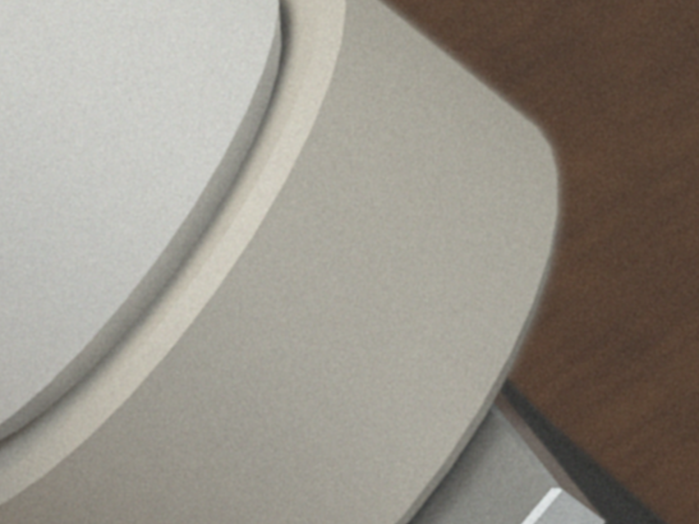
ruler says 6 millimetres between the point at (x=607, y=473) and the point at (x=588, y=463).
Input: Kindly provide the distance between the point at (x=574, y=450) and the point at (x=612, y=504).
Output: Approximately 6 millimetres
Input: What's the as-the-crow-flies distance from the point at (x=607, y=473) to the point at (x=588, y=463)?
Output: 6 millimetres
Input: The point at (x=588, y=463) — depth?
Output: Approximately 279 millimetres
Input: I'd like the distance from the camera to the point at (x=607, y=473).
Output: Approximately 285 millimetres
